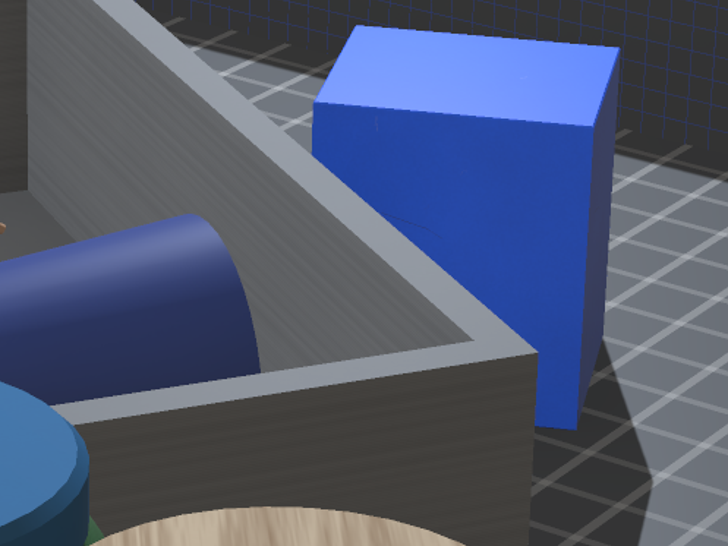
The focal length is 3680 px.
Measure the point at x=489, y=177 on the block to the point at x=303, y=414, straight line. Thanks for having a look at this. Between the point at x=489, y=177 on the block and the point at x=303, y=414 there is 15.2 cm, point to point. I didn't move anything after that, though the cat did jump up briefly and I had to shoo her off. A straight line from the point at x=489, y=177 on the block to the point at x=303, y=414 would be 15.2 cm long.
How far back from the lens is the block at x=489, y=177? The camera depth at the block at x=489, y=177 is 86.7 cm.
